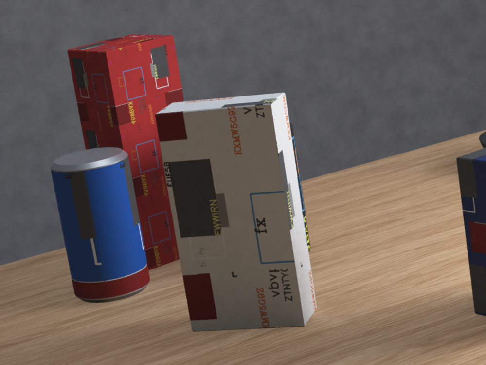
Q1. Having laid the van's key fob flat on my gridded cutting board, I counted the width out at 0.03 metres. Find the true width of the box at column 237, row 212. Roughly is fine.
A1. Approximately 0.1 metres.

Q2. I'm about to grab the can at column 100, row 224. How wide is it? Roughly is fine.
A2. Approximately 0.06 metres.

